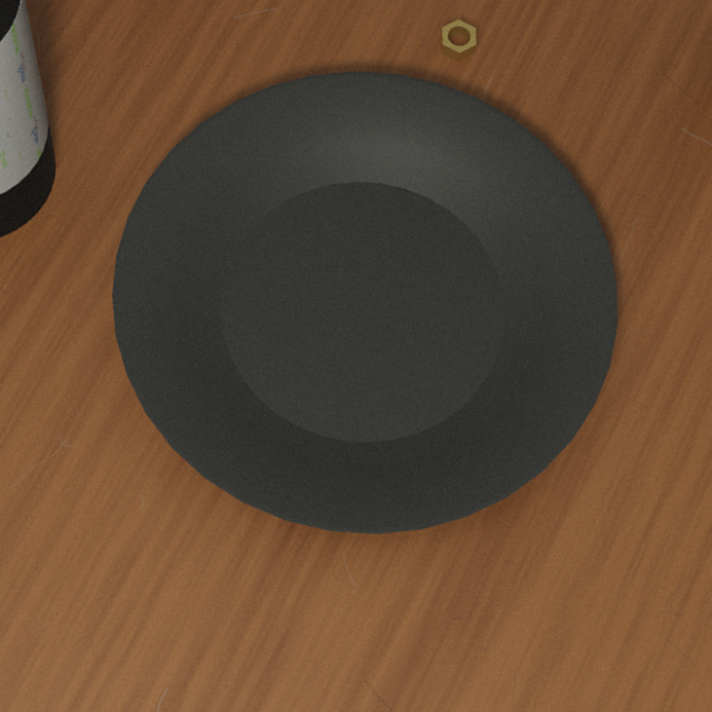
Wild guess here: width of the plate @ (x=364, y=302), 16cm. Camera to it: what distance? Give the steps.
Actual size ~ 22.2 cm
Endpoints: (113, 302), (617, 302)
Size in pixels = 617 - 113 = 504 px
Focal length ~ 1960 px
Distance = focal length * actual size / size in pixels = 1960 * 22.2 / 504 = 86.3 cm
